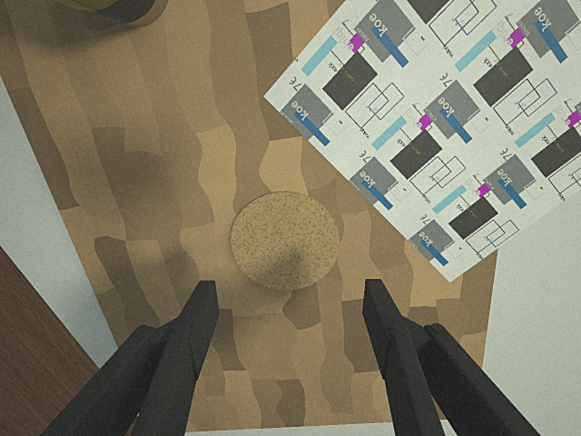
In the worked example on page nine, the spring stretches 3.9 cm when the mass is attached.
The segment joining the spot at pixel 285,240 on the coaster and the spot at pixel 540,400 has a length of 30.7 cm.
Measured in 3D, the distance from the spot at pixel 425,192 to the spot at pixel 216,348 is 23.3 cm.
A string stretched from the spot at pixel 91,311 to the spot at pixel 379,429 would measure 31.6 cm.
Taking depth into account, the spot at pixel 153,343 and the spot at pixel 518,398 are 36.1 cm apart.
